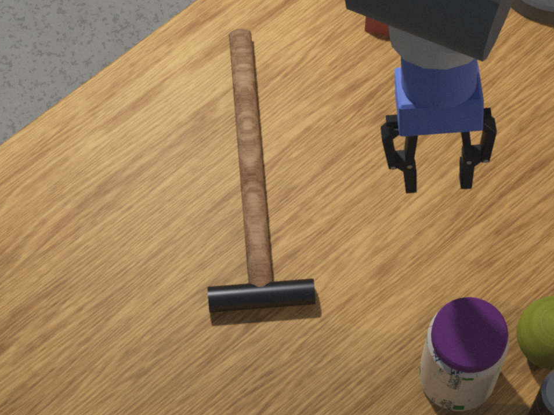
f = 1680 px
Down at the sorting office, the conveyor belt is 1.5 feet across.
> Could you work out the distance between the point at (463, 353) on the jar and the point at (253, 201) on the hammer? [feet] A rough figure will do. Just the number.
1
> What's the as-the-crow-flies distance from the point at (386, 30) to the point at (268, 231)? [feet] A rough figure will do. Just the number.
1
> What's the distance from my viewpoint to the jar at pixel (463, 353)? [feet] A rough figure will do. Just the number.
5
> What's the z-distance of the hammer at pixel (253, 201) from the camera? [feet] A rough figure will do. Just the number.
6
